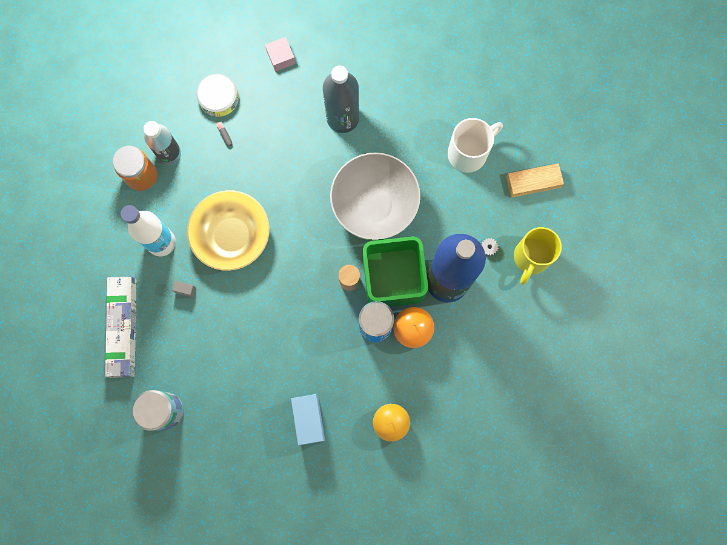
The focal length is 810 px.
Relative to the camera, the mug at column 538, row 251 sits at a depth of 166 cm.
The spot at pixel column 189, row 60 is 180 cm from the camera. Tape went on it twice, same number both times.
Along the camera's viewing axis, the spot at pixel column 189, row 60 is 180 cm out.
